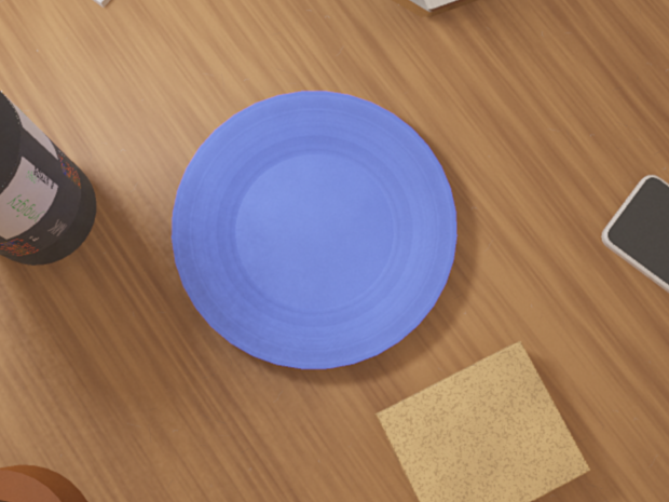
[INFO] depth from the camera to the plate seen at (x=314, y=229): 60.7 cm
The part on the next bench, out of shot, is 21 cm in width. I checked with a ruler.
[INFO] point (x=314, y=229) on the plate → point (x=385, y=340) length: 10.2 cm
